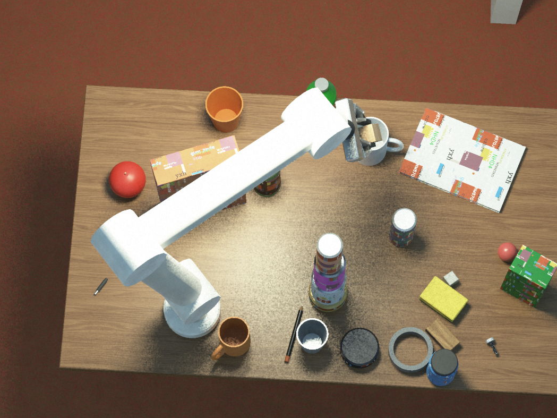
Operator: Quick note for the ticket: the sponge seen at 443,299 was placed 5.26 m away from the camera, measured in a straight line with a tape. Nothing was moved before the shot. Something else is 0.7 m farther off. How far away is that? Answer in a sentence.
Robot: That would be 5.96 m.
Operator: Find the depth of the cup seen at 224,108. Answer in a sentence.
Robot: The distance between the lens and the cup seen at 224,108 is 5.47 m.
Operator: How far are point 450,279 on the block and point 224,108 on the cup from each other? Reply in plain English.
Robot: Straight-line distance, point 450,279 on the block to point 224,108 on the cup: 0.87 m.
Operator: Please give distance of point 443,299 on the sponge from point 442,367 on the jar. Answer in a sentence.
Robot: As the crow flies, point 443,299 on the sponge to point 442,367 on the jar is 0.25 m.
